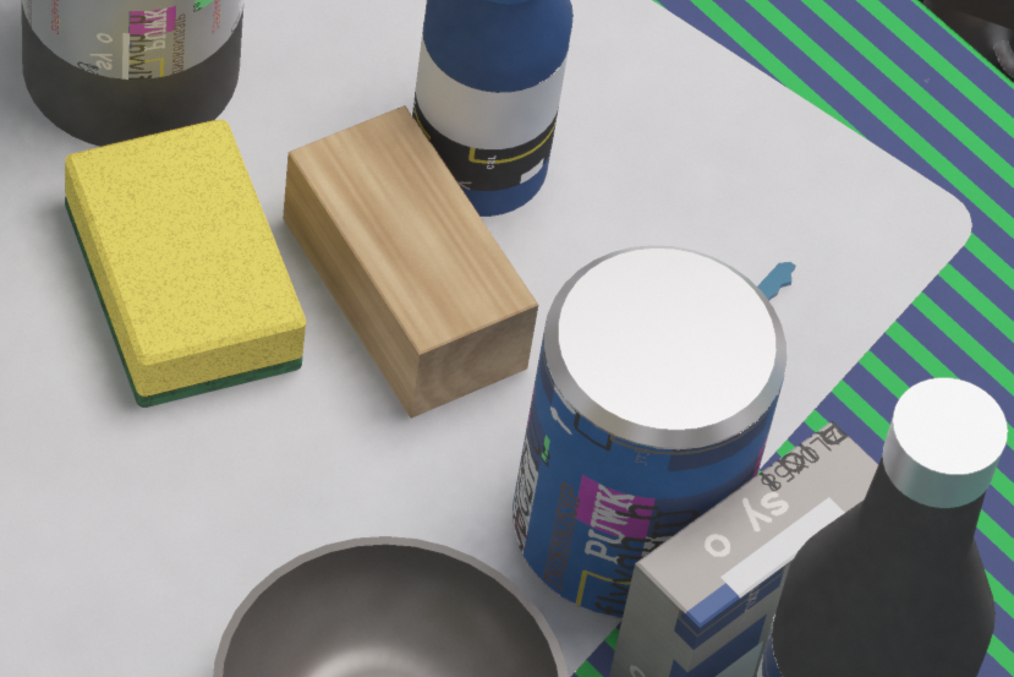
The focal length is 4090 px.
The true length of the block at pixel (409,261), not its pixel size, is 9.9 cm.
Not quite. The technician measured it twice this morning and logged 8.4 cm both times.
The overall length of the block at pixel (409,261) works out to 8.4 cm.
